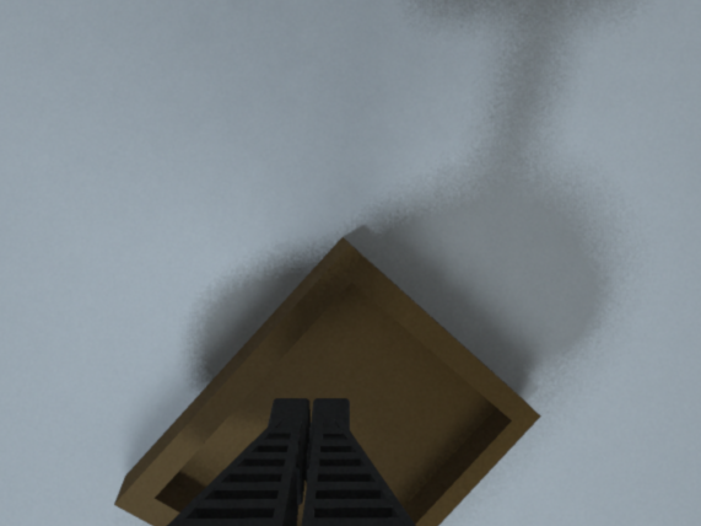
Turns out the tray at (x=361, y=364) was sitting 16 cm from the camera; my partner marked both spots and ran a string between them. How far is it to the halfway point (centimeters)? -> 8 cm
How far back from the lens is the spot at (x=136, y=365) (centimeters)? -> ~14.9 cm
